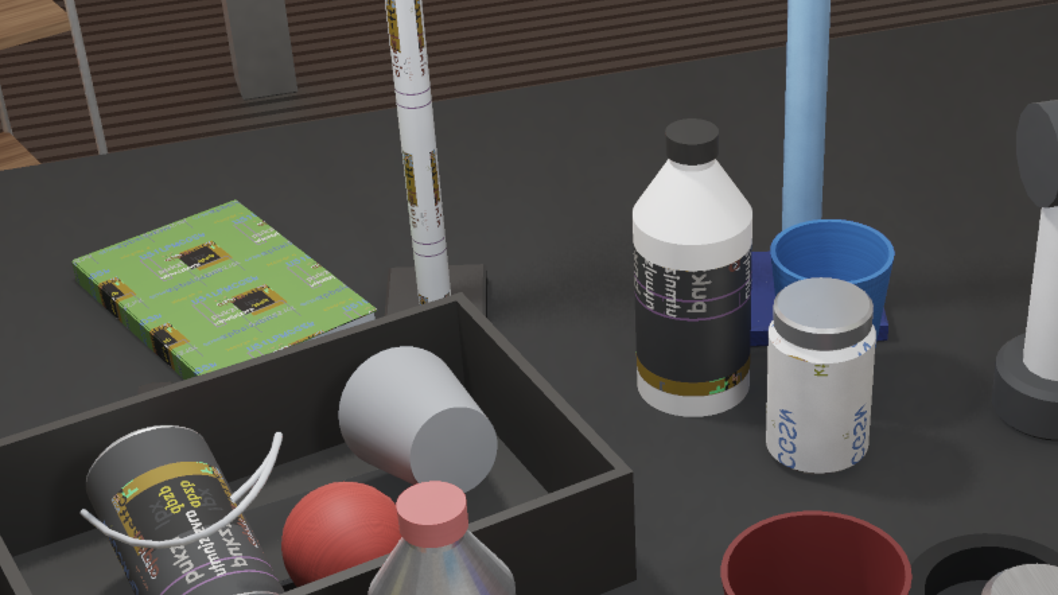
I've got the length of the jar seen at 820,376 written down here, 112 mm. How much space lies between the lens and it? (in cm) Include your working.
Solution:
Actual span = 11.2 cm (from the question)
Edges: (816, 474), (824, 278)
Apparent span = √((824 − 816)² + (474 − 278)²) = 196 px
Focal length ≈ 1960 px
Distance = focal length × actual span ÷ apparent span = 1960 × 11.2 ÷ 196 = 112.0 cm
